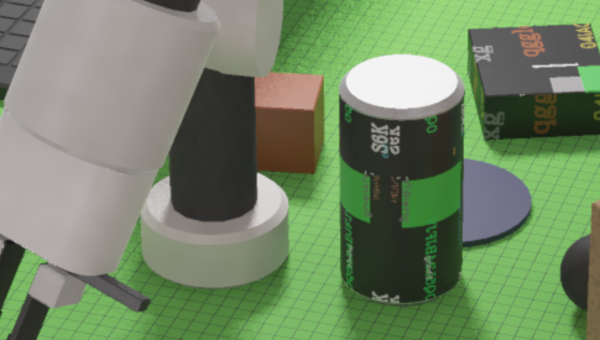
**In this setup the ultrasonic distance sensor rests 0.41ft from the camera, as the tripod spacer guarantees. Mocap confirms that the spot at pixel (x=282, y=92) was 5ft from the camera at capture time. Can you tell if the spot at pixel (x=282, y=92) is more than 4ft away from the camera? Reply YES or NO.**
YES

